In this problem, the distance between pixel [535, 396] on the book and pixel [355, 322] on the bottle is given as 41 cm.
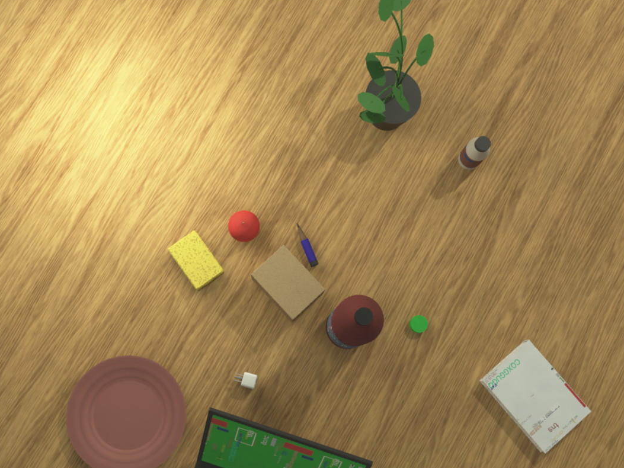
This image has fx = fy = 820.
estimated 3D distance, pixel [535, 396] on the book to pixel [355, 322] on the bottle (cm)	41
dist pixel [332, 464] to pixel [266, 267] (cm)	33
